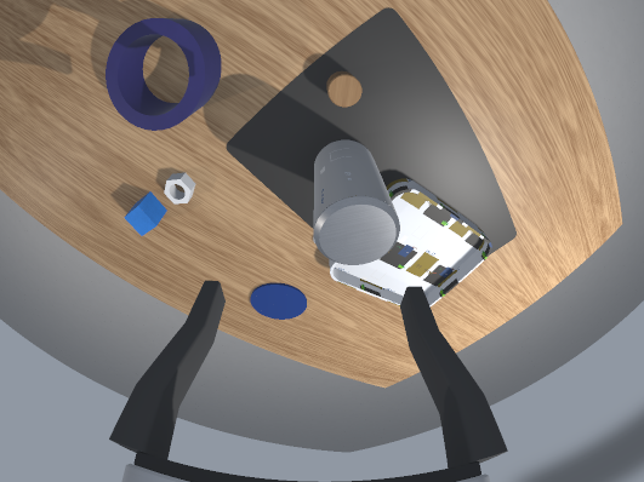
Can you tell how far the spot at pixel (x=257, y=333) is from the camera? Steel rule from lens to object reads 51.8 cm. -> 51.8 cm
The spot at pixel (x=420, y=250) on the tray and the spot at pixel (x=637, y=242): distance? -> around 265.6 cm
